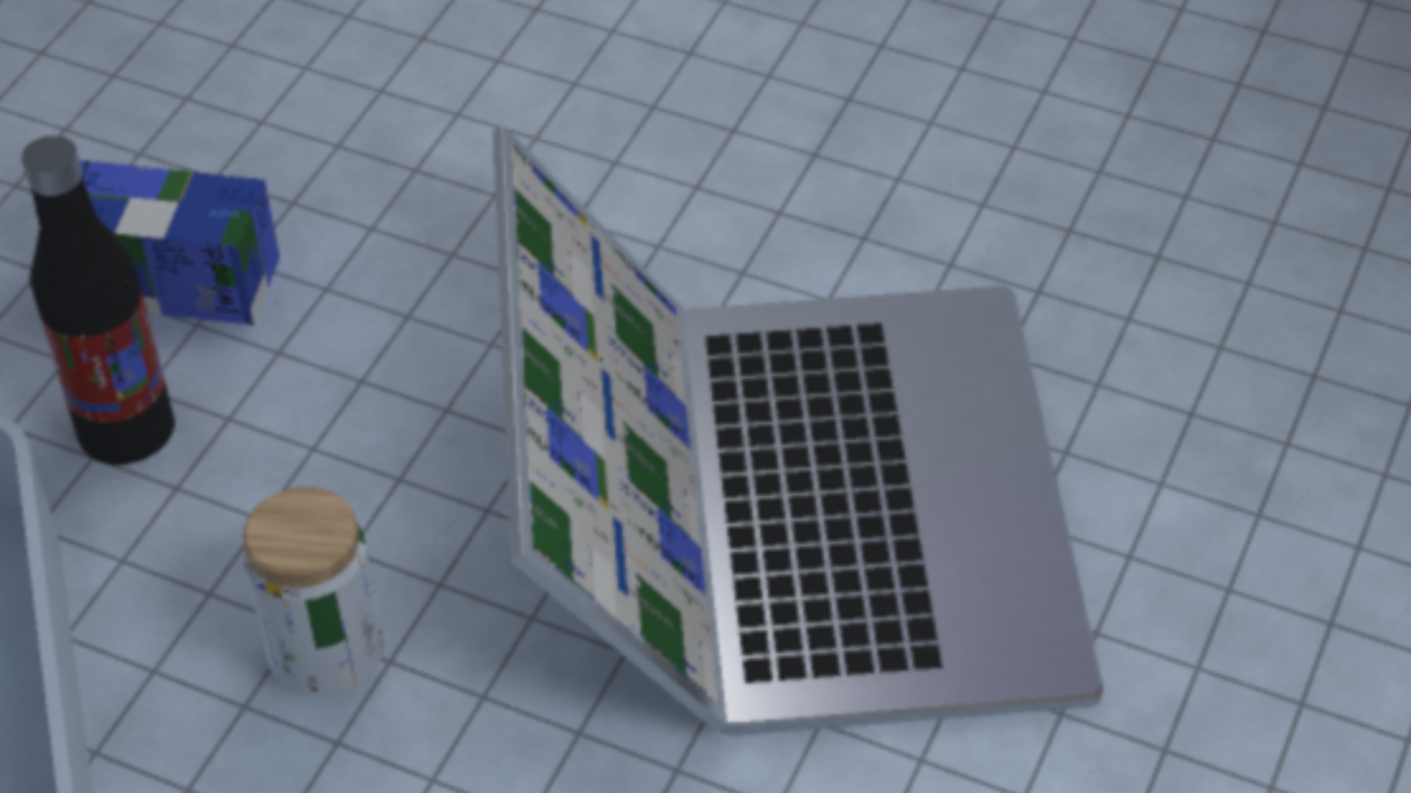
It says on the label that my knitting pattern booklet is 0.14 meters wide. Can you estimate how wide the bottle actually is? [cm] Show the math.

Depth ≈ 148.8 cm
Opposite edges: (38, 314), (139, 285)
Span in pixels = √((139 − 38)² + (314 − 285)²) = 105 px
Focal length ≈ 2600 px
Physical span = depth × span in pixels ÷ focal length = 148.8 × 105 ÷ 2600 = 6.0 cm
